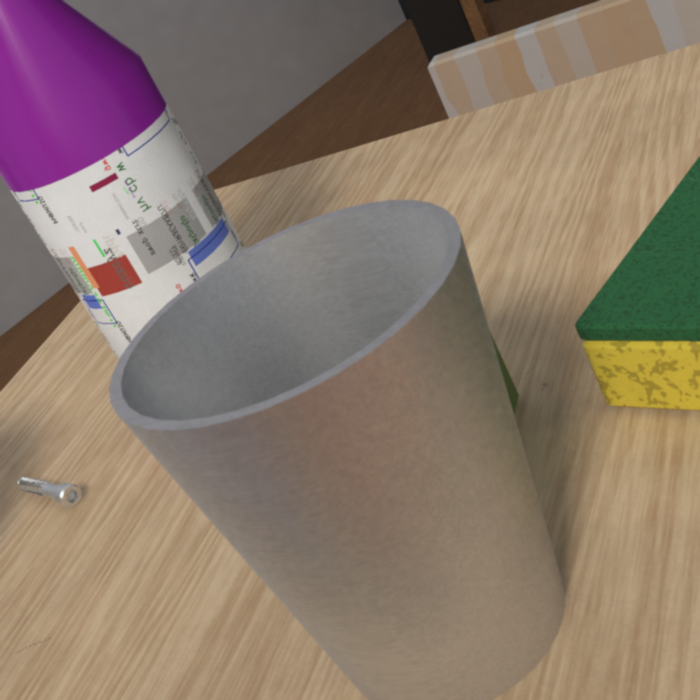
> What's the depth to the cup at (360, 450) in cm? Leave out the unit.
22.6
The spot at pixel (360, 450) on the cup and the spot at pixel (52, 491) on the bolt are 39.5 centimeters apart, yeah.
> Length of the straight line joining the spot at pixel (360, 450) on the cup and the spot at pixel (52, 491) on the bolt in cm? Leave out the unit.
39.5
